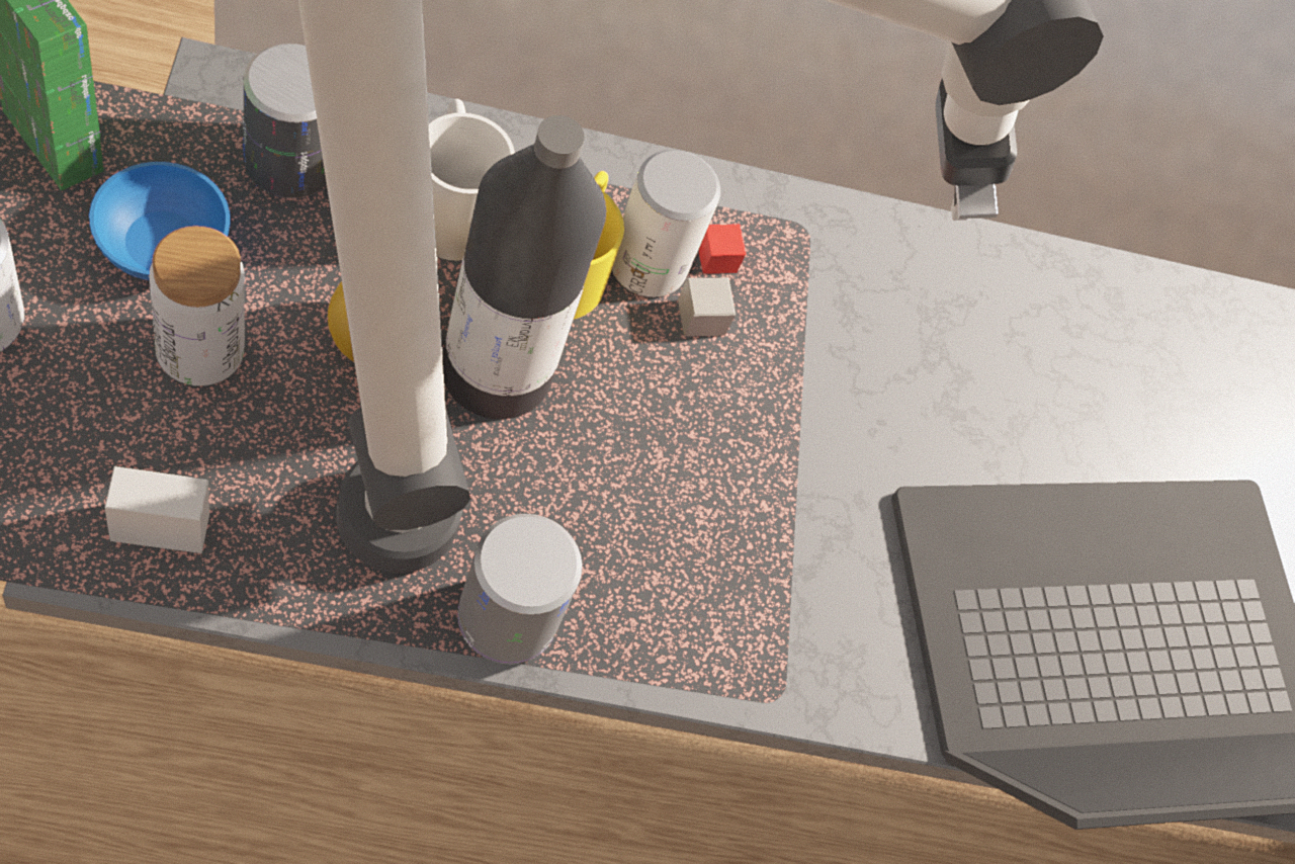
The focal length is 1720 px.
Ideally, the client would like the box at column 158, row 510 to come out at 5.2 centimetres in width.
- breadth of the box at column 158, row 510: 6.9 centimetres
